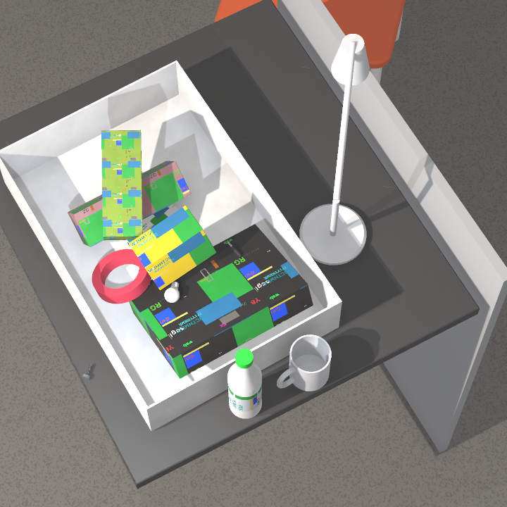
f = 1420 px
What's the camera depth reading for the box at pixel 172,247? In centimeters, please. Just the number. 253
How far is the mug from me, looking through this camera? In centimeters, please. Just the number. 261
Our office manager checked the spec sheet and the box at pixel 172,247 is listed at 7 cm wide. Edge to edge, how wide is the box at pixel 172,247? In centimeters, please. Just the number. 7
